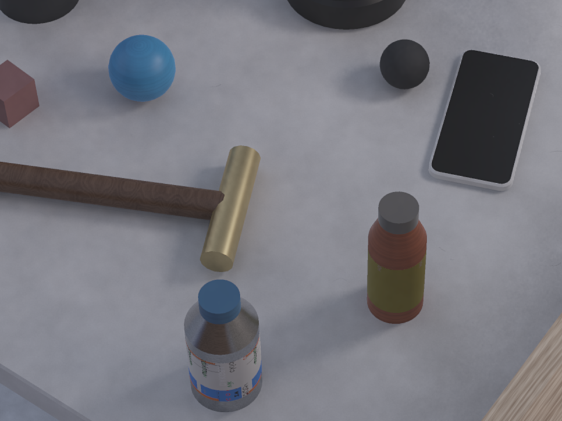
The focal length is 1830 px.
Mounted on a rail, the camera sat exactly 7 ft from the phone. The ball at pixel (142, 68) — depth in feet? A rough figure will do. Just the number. 7
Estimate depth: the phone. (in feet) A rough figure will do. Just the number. 7
